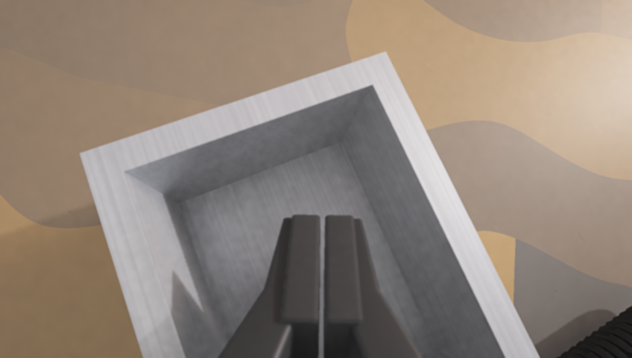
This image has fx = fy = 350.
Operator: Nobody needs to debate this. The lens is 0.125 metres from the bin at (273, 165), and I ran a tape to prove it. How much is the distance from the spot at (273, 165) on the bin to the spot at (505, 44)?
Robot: 0.119 metres
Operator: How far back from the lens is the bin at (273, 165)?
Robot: 0.125 metres
